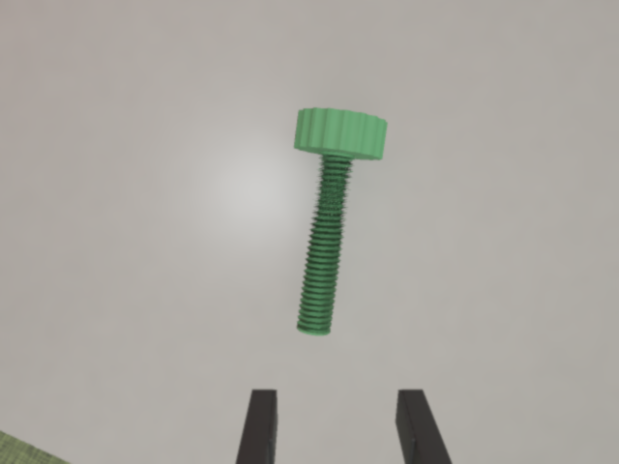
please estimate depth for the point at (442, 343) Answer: Maybe 294mm.
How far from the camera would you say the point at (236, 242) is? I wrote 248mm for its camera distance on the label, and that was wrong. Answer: Somewhere near 268mm.
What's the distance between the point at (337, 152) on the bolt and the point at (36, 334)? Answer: 195mm
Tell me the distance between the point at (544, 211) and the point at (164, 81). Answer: About 244mm apart.
